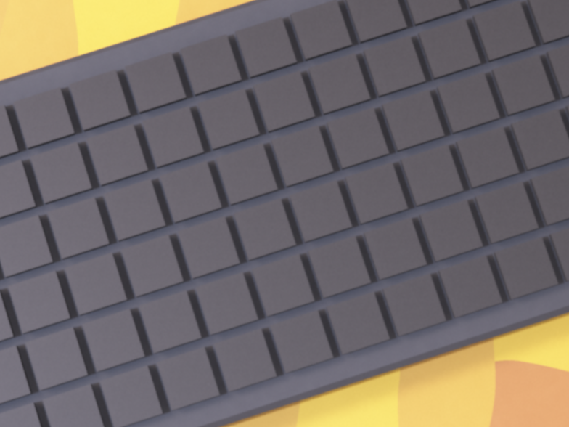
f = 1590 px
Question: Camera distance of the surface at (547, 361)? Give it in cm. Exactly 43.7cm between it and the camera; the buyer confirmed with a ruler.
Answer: 43.7

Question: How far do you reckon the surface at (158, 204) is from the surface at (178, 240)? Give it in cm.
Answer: 1.1

